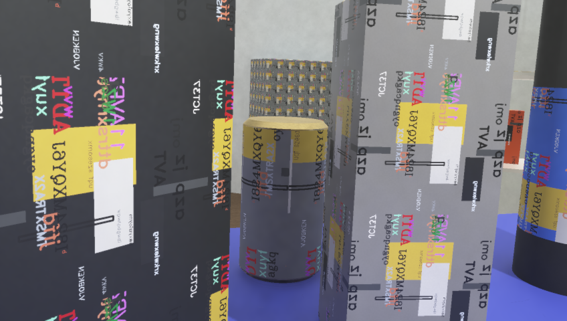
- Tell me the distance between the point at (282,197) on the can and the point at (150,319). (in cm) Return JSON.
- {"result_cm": 15.3}
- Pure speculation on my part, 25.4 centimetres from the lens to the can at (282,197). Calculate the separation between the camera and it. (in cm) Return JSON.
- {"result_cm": 38.5}
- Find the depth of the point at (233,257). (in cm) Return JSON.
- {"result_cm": 45.2}
